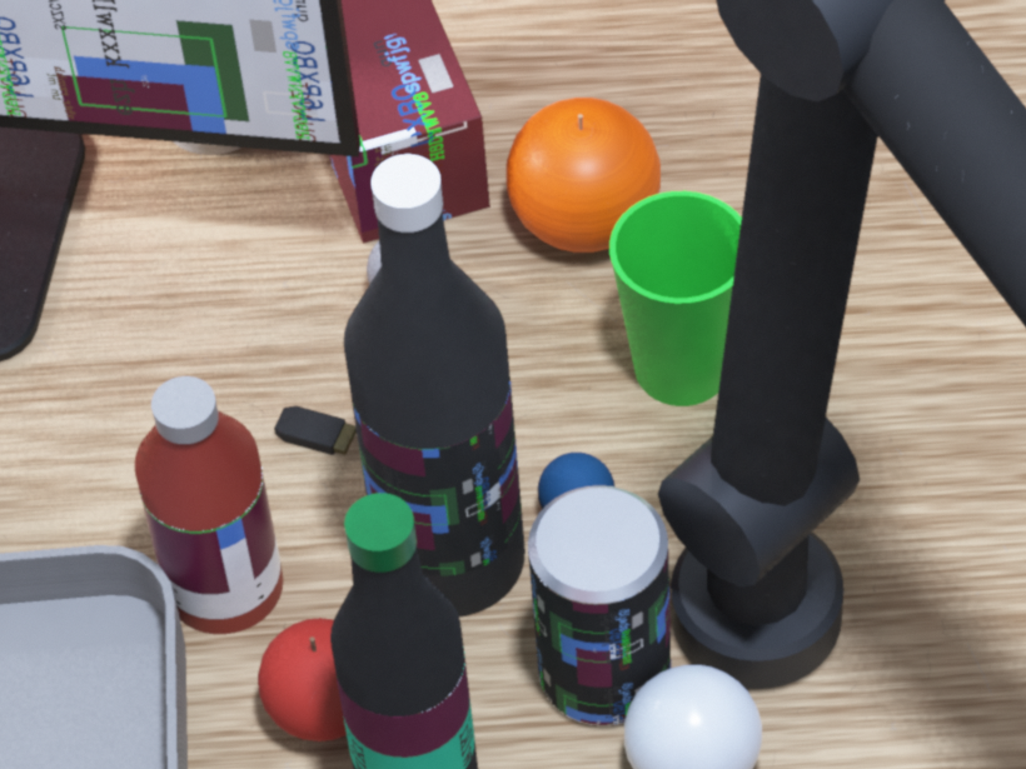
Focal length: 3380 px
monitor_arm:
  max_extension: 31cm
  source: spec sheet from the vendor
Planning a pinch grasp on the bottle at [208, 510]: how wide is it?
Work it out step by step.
Distance ≈ 163.1 cm
Edges: (146, 518), (266, 491)
Size in the image = √((266 − 146)² + (518 − 491)²) = 123 px
Physical size = distance × size in the image ÷ focal length = 163.1 × 123 ÷ 3380 = 5.9 cm
